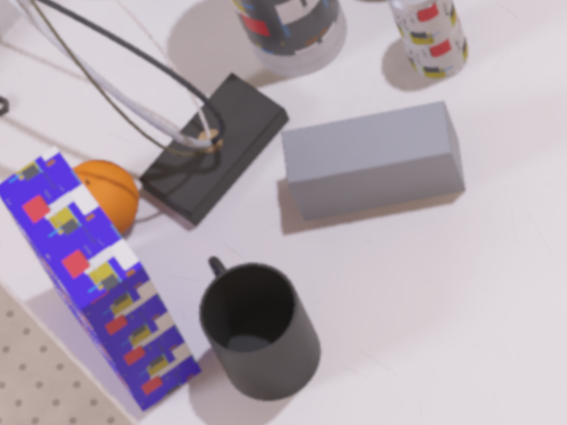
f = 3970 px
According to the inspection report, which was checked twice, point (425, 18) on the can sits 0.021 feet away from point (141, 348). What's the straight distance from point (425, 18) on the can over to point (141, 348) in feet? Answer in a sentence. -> 0.021 feet can't be right. It looks like about 1.2 feet.
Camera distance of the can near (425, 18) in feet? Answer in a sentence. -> It's roughly 11.2 feet from the lens.
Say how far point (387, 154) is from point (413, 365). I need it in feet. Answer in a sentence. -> They're about 0.6 feet apart.
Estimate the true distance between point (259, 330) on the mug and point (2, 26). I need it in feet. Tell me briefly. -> roughly 1.3 feet
